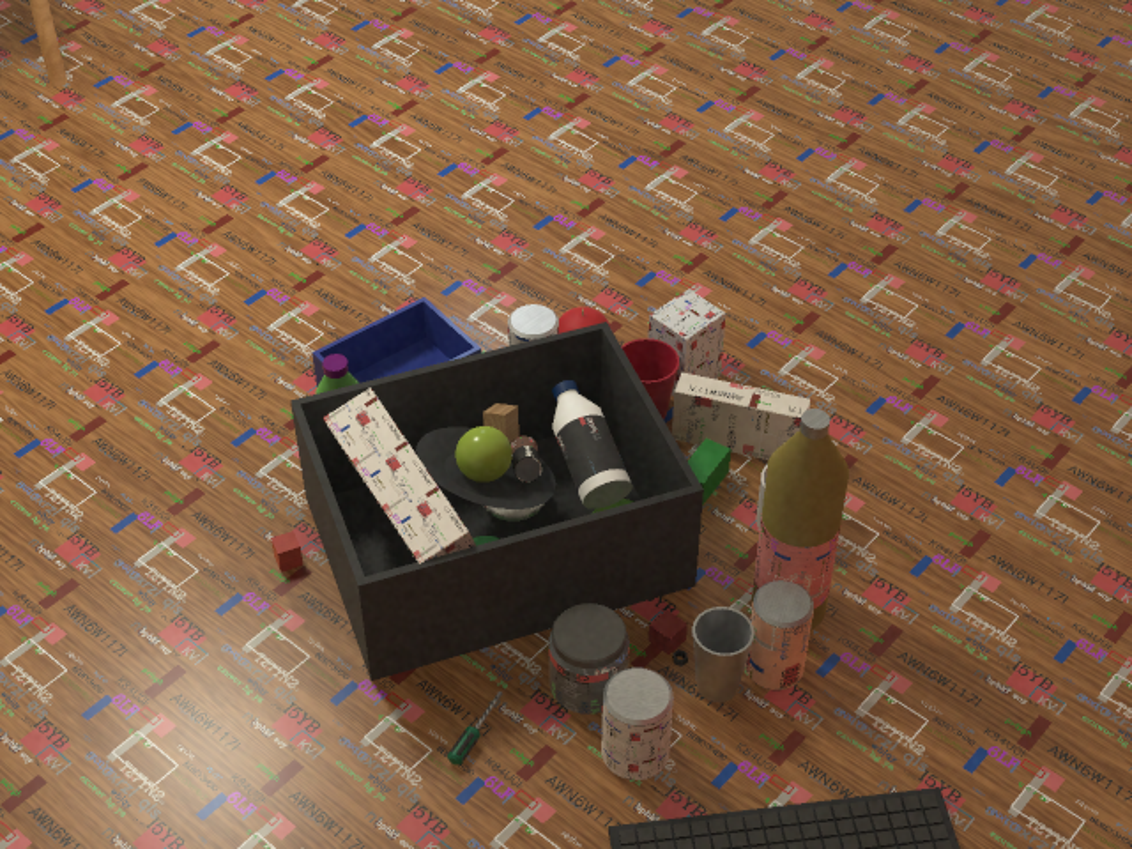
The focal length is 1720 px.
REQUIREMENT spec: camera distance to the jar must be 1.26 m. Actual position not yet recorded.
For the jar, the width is 0.09 m.
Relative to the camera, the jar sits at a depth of 1.85 m.
